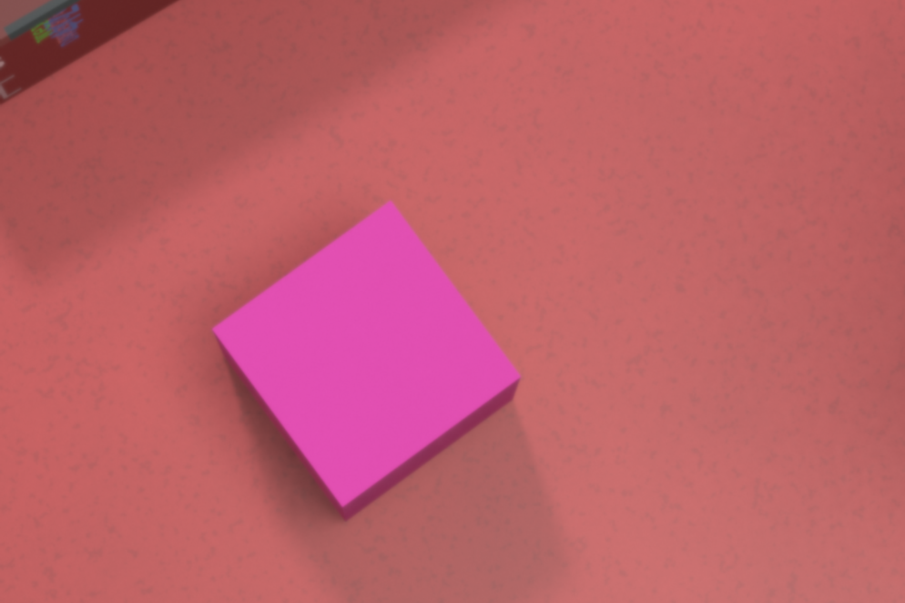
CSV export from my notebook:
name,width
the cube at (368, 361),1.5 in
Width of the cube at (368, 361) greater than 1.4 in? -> Yes.
